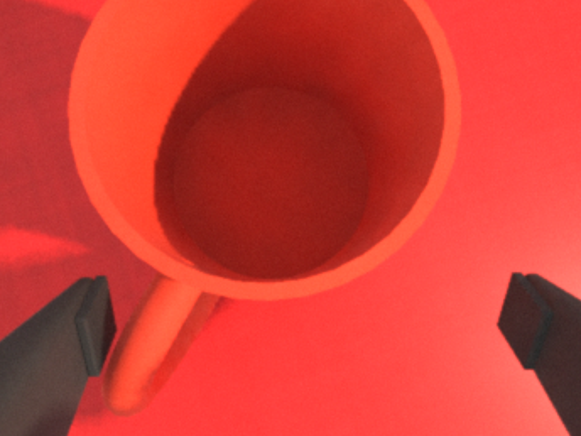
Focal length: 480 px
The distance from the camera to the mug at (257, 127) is 0.17 metres.
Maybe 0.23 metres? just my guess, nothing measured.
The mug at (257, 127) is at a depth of 0.17 metres.
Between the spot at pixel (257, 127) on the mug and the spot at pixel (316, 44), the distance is 0.04 metres.
